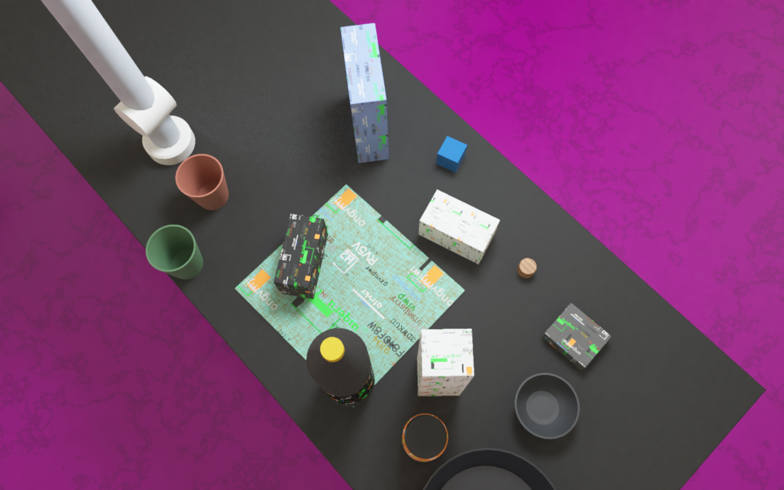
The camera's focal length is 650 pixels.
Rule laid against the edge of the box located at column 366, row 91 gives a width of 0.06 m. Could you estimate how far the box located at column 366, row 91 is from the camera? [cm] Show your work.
Real span: about 6.0 cm (your figure)
Edges: (349, 95), (385, 90)
Span in the image = sqrt((385 - 349)^2 + (95 - 90)^2) = 36 px
Distance from the camera = focal length * real span / span in the image = 650 * 6.0 / 36 = 108.3 cm
